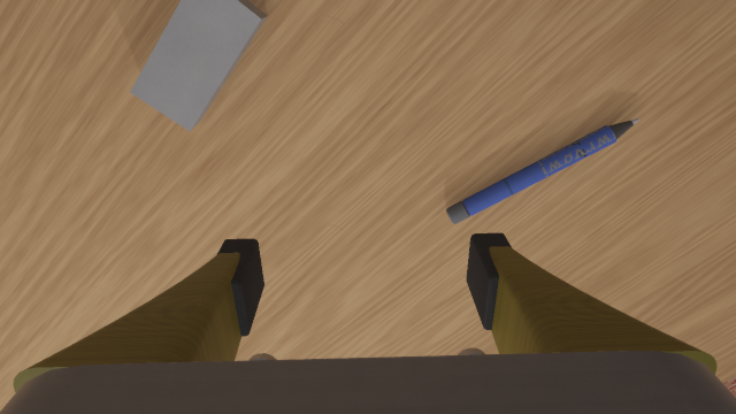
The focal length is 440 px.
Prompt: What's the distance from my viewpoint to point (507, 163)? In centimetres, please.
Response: 24 cm

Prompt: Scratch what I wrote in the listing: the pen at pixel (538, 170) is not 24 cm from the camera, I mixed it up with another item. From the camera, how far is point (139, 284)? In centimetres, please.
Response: 27 cm

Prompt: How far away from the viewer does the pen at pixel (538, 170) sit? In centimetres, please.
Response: 23 cm

